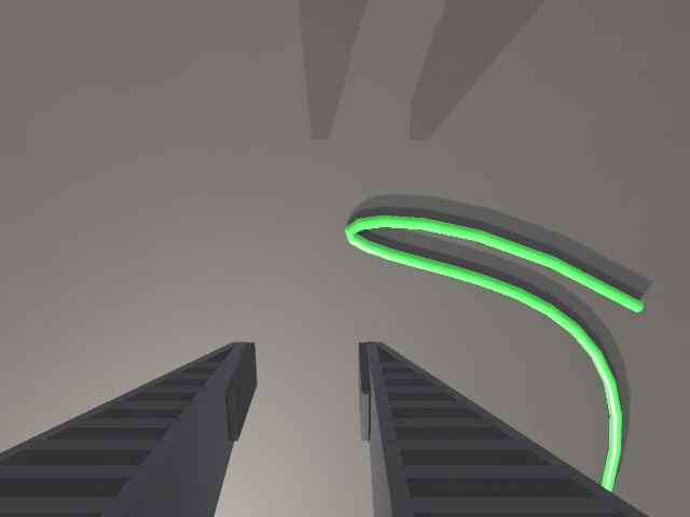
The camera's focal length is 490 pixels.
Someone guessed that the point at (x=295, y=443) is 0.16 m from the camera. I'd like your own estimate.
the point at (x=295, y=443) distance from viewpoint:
0.21 m
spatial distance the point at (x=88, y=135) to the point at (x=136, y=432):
0.13 m
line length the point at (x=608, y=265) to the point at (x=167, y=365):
0.17 m
